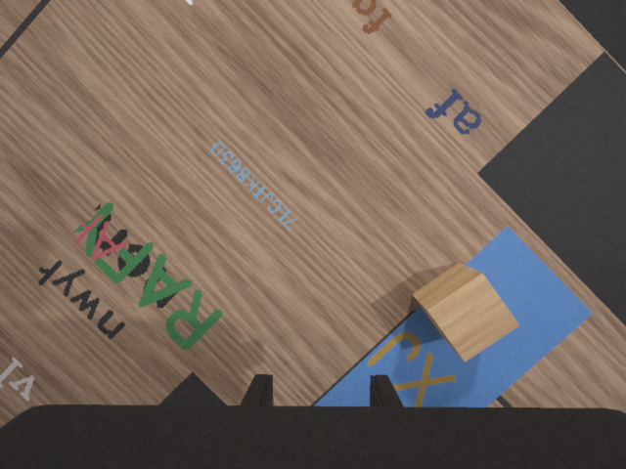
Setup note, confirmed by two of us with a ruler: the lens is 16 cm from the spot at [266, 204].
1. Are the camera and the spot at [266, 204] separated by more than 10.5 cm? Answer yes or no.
Yes
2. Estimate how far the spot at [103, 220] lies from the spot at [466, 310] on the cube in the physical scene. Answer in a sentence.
A string stretched from the spot at [466, 310] on the cube to the spot at [103, 220] would measure 15.9 cm.
